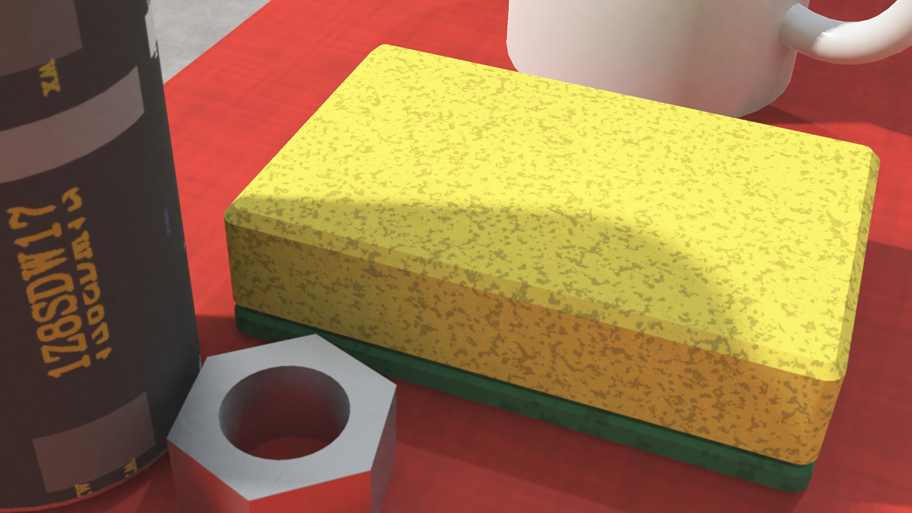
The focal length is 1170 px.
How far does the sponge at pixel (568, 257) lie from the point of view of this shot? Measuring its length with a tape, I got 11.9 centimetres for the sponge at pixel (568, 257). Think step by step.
True span = 11.9 cm (given)
Edges: (274, 158), (853, 326)
Span in the image = √((853 − 274)² + (326 − 158)²) = 603 px
Distance from the camera = focal length × true span / span in the image = 1170 × 11.9 / 603 = 23.1 cm
